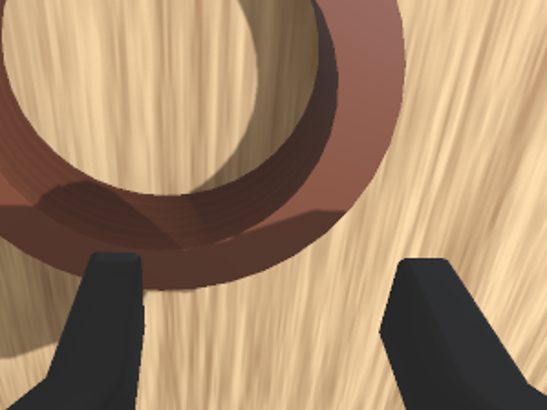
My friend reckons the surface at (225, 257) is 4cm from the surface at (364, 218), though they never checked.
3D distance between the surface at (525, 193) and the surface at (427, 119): 4cm
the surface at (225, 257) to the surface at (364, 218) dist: 5cm
